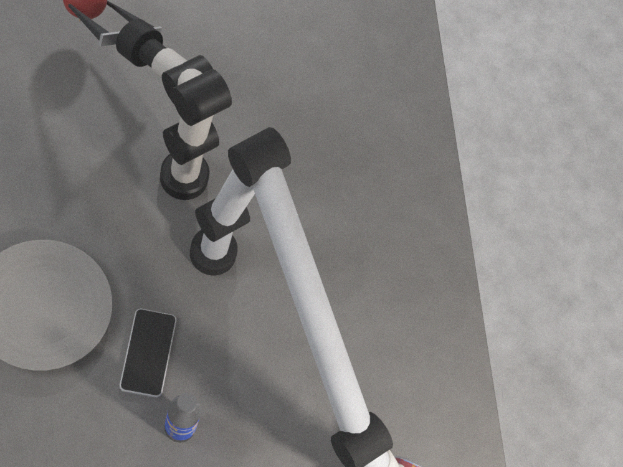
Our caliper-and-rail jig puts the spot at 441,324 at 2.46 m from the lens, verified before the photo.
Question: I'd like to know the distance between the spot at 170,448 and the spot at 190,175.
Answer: 0.51 m

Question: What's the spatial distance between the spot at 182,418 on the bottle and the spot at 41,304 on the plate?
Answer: 0.37 m

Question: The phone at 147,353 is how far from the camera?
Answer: 2.33 m

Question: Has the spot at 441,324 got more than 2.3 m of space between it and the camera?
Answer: Yes

